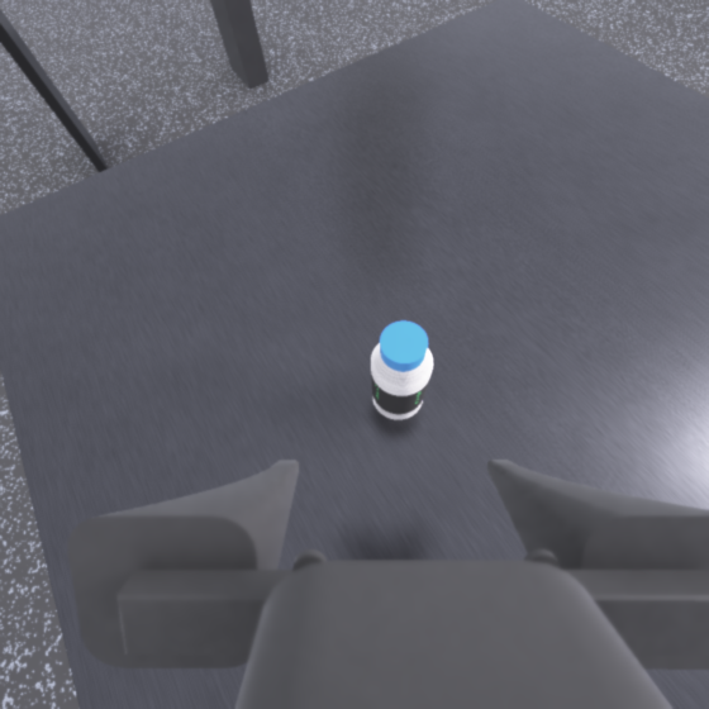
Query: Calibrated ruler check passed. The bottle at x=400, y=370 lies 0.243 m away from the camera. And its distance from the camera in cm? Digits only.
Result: 24.3
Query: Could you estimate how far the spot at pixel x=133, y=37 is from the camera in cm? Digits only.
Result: 205.2
